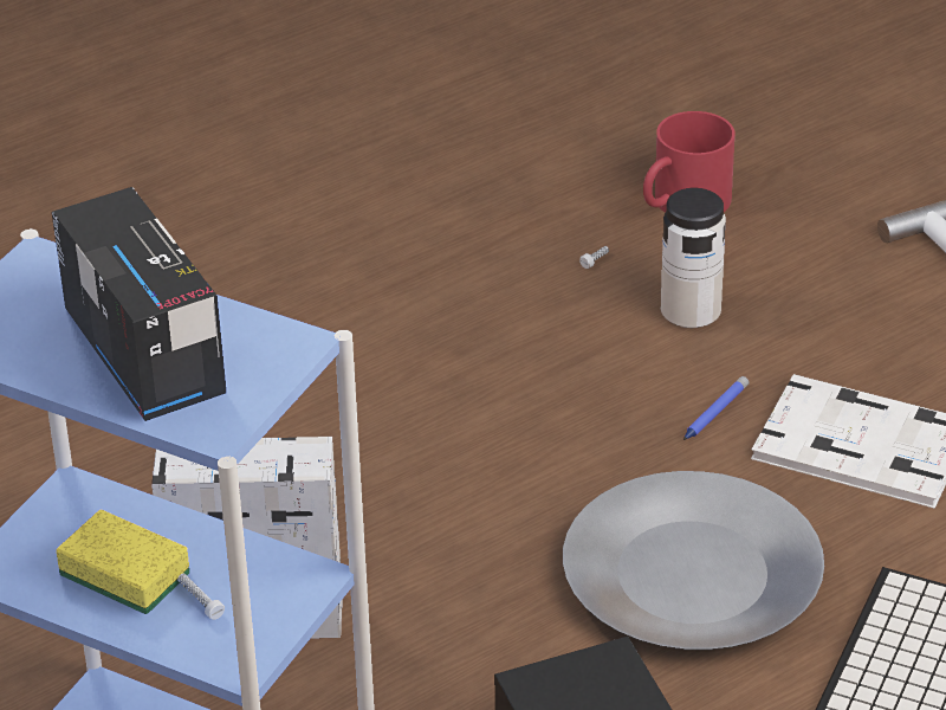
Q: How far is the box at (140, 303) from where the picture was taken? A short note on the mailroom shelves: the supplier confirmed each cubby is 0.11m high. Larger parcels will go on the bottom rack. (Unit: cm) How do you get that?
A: Real size ≈ 18.1 cm
Edges: (72, 204), (209, 398)
Size in the image = √((209 − 72)² + (398 − 204)²) = 237 px
Focal length ≈ 2670 px
Distance from the camera = focal length × real size / size in the image = 2670 × 18.1 / 237 = 203.9 cm
